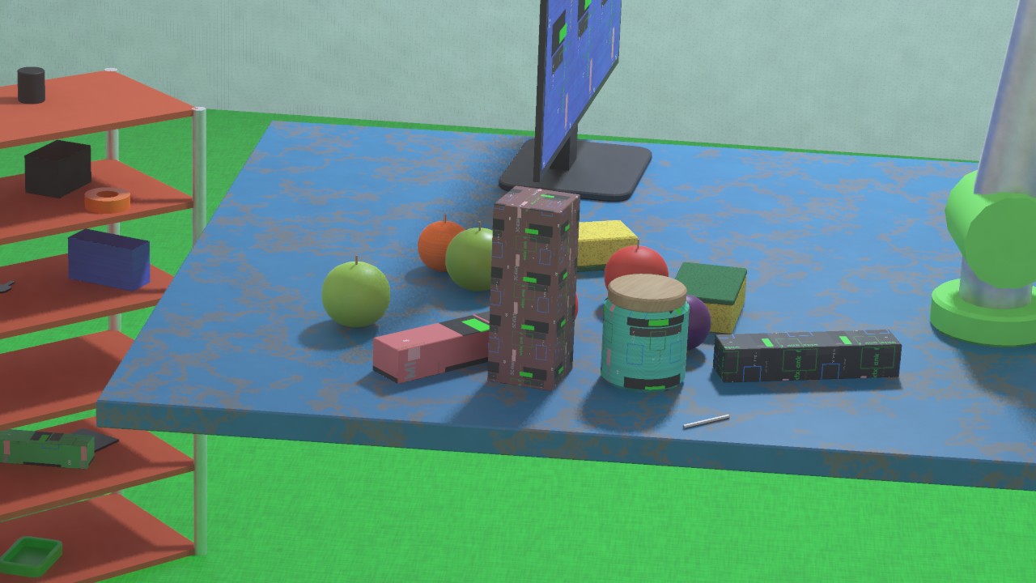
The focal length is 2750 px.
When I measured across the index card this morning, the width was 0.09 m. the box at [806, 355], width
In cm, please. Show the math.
Depth ≈ 288.7 cm
Endpoints: (806, 332), (808, 379)
Size in pixels = √((808 − 806)² + (379 − 332)²) = 47 px
True size = depth × size in pixels ÷ focal length = 288.7 × 47 ÷ 2750 = 4.9 cm
